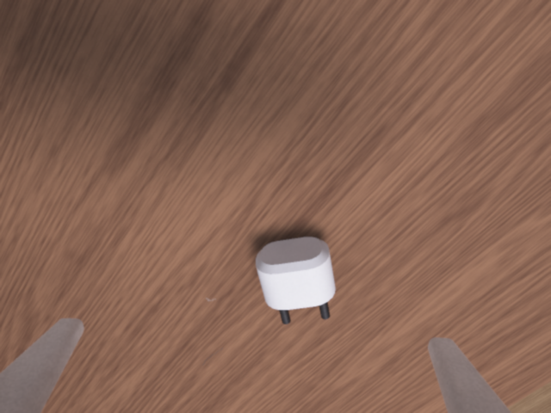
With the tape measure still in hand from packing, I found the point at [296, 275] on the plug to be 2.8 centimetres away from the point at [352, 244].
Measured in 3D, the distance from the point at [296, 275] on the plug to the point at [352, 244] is 2.8 centimetres.
